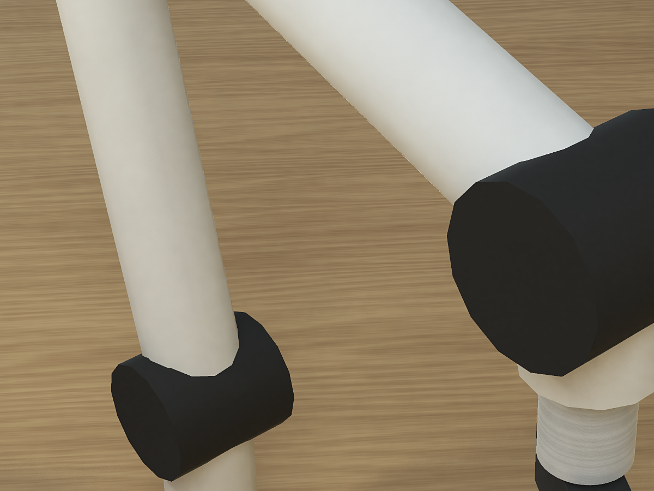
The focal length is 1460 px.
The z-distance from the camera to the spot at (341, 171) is 66 inches.
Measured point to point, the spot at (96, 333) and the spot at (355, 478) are 12.9 inches apart.
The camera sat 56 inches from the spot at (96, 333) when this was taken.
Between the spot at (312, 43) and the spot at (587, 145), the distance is 6.1 inches.
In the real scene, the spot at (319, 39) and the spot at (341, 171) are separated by 37.7 inches, point to point.
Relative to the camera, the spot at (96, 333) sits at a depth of 56 inches.
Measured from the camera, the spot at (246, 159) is 66.7 inches away.
